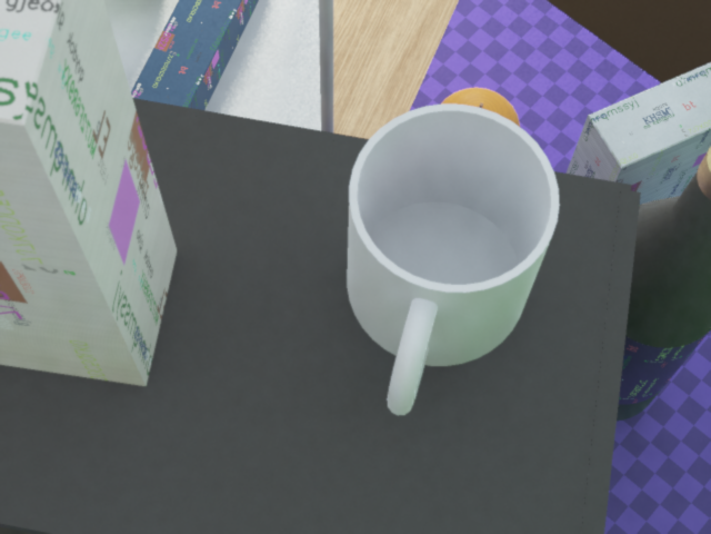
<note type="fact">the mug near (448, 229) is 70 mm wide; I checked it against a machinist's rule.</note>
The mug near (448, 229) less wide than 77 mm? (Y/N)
Y.
